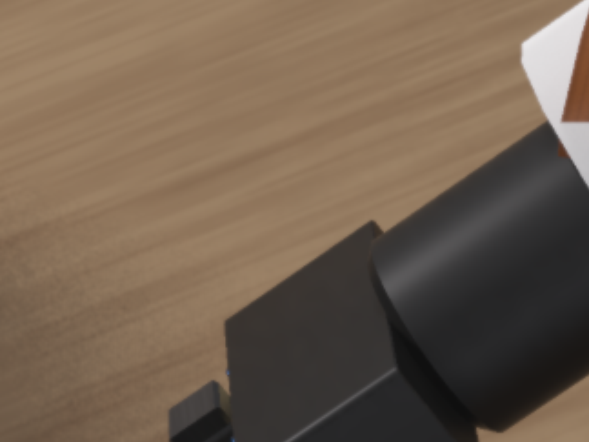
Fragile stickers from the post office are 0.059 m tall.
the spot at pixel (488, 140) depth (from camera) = 1.1 m
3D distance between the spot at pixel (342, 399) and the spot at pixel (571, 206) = 0.06 m
